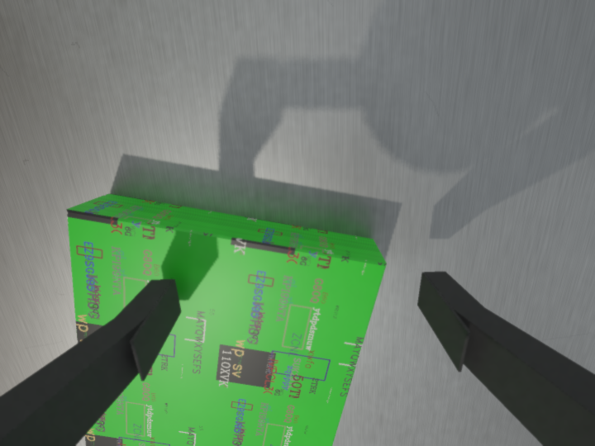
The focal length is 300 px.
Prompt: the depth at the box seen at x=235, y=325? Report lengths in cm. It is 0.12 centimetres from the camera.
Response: It looks closer to 12.9 centimetres, so I'd double-check that 0.12 centimetres.

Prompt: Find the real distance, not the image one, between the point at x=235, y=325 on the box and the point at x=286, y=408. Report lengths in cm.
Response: 5.1 centimetres

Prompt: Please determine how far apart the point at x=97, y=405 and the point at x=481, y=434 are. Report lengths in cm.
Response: That's roughly 20.8 centimetres.

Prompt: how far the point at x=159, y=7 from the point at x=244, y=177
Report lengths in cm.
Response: My estimate is 7.1 centimetres.

